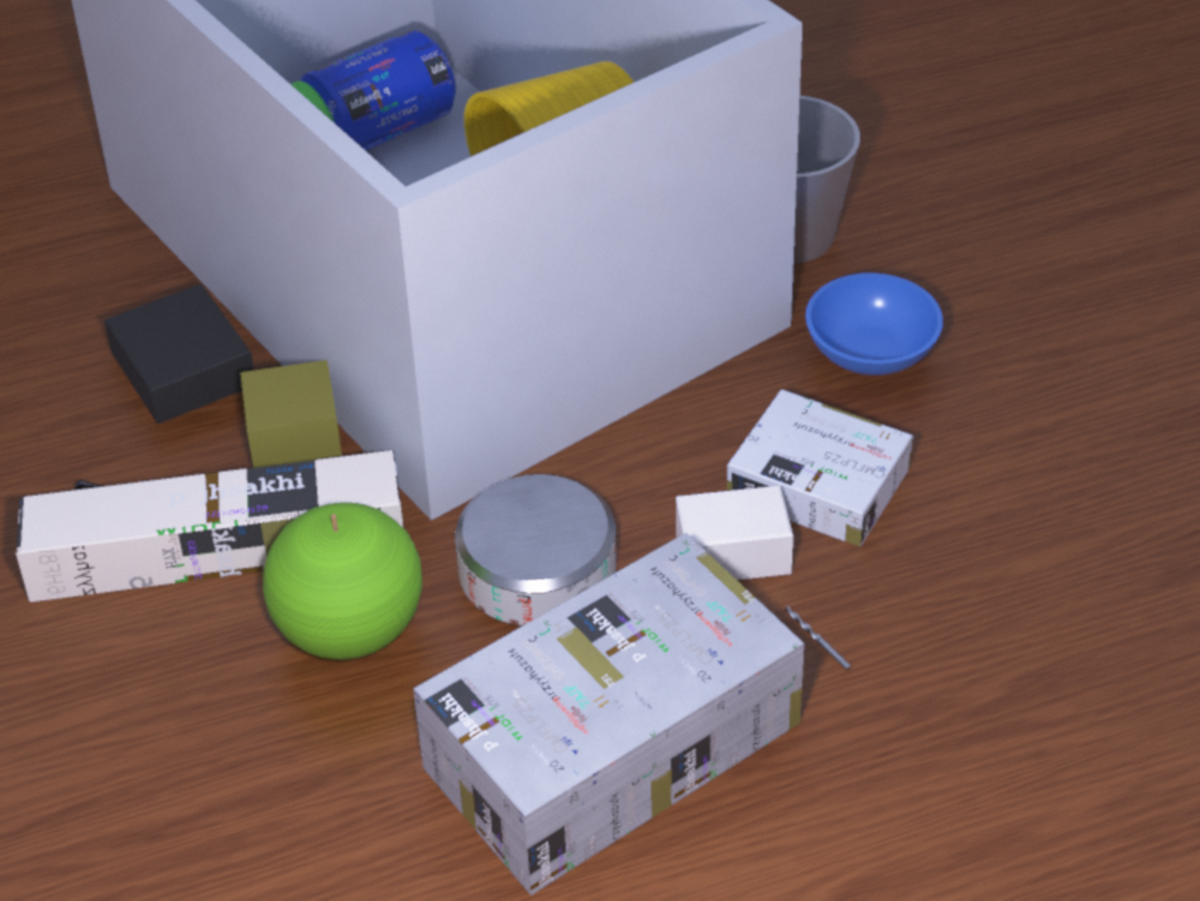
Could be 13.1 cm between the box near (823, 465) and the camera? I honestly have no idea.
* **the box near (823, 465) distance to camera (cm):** 124.2
